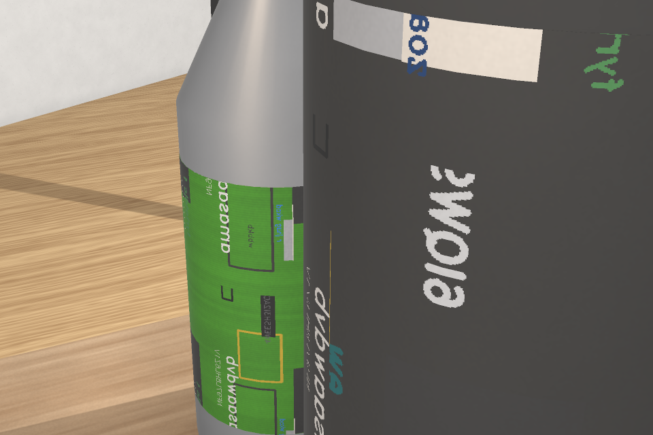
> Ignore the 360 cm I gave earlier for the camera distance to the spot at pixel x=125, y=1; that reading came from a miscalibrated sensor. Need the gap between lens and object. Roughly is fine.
Around 361 cm.
